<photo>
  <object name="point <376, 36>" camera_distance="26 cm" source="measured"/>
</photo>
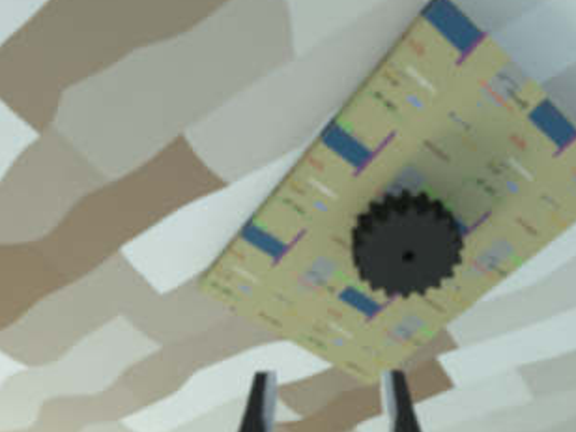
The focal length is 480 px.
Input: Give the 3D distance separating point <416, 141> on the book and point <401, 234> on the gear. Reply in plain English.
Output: The 3D distance between point <416, 141> on the book and point <401, 234> on the gear comes to 5.4 cm.
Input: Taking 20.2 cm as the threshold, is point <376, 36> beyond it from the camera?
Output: yes
